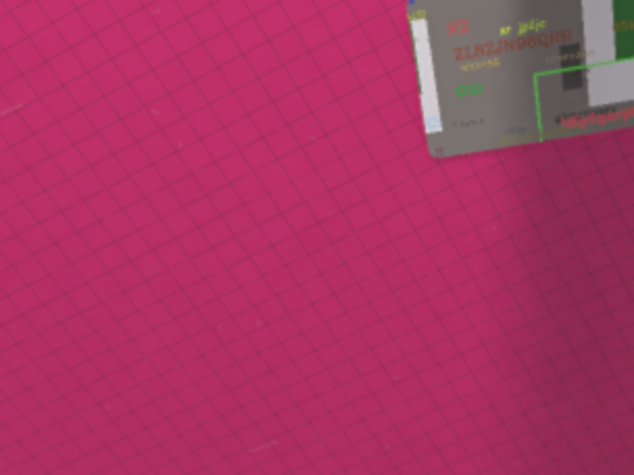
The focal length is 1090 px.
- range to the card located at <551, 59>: 33cm
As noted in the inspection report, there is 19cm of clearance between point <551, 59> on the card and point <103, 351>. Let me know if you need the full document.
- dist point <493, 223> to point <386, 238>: 4cm
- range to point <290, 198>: 37cm
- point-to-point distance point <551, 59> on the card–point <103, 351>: 19cm
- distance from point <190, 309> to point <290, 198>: 6cm
